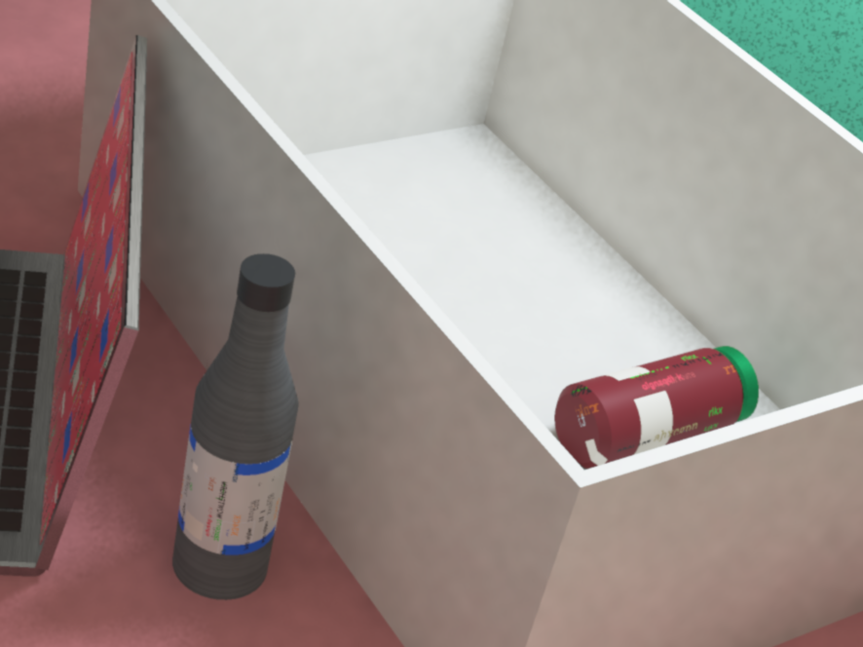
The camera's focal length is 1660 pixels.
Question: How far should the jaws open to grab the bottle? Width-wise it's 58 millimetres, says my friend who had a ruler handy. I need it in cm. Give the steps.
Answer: Real size = 5.8 cm (given)
No estimate is needed, so the answer is 5.8 cm.
